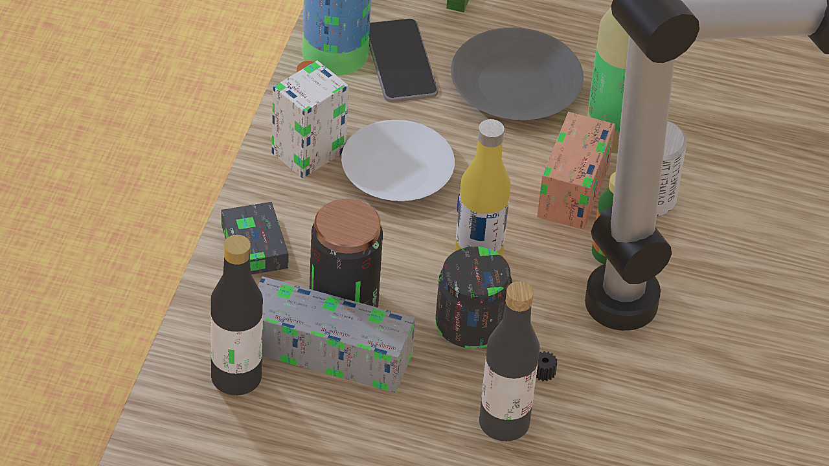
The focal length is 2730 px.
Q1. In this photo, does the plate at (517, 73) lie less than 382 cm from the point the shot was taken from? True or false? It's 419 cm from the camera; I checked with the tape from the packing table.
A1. false

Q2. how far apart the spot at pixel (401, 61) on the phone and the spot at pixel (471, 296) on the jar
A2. approx. 58 cm

